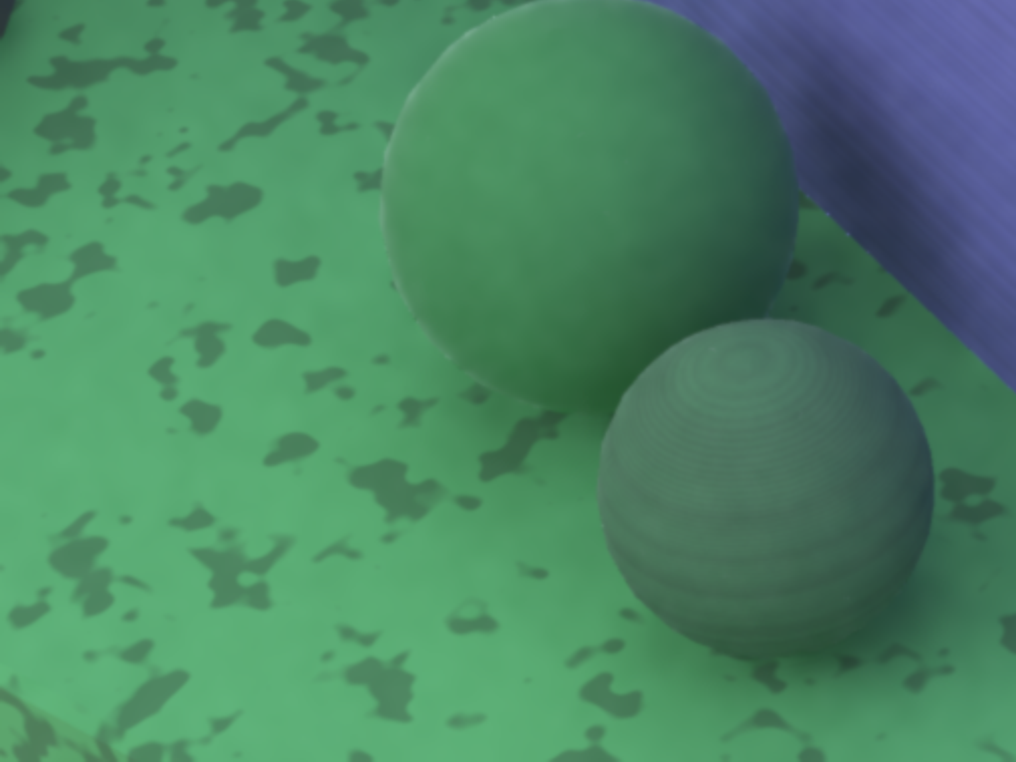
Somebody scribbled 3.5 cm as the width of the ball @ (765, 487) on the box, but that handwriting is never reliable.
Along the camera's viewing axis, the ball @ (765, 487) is 56.9 cm out.
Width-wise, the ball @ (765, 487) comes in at 4.2 cm.
